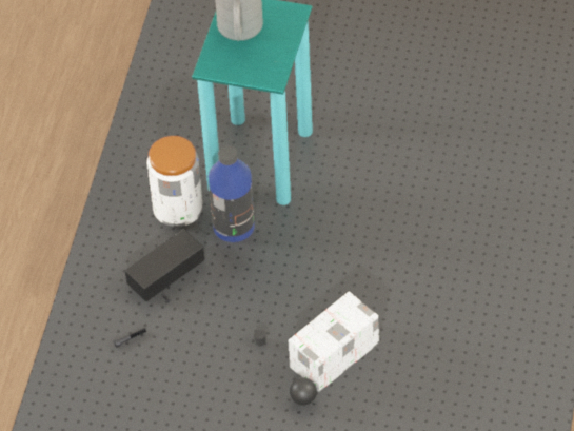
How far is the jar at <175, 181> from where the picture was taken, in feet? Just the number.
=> 12.5
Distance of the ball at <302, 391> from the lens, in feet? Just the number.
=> 12
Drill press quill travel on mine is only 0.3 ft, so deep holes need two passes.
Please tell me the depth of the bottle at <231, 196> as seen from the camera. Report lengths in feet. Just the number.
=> 12.5
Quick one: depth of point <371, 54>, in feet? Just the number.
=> 13.5
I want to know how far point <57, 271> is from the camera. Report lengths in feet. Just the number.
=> 15.8
